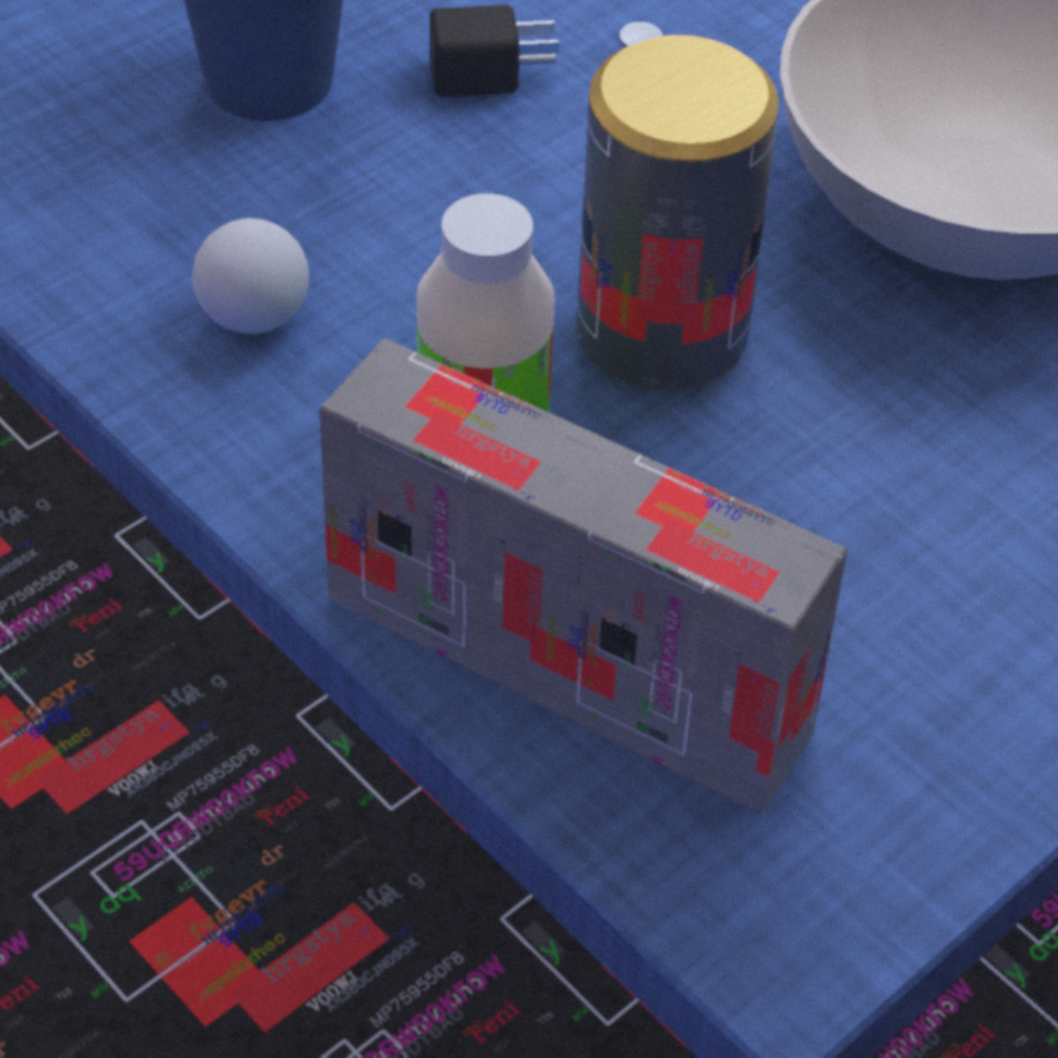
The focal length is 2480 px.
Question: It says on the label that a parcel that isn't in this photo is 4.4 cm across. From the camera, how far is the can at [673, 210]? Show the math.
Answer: True size ≈ 6.4 cm
Edge pixels: (584, 207), (763, 217)
Apparent size = √((763 - 584)² + (217 - 207)²) = 179 px
Depth = focal length × true size / apparent size = 2480 × 6.4 / 179 = 88.7 cm
